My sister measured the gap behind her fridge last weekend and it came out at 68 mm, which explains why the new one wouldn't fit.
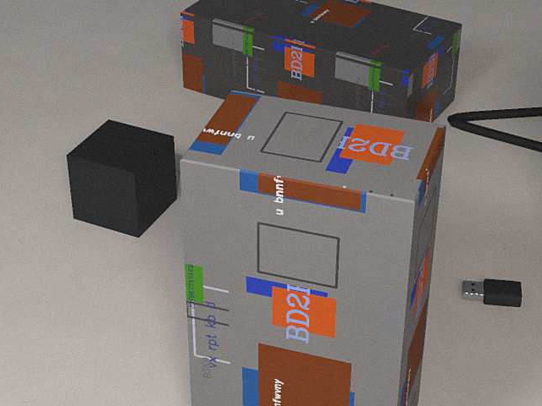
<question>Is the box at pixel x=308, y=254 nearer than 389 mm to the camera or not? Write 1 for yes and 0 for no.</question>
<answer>0</answer>
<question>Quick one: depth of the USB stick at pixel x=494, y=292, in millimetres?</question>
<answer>667 mm</answer>
